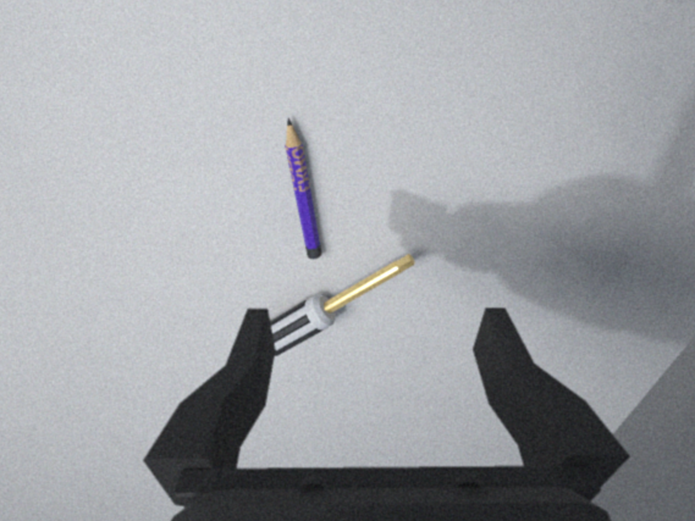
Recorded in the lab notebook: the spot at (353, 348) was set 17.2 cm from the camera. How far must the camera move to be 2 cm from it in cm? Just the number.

15.2

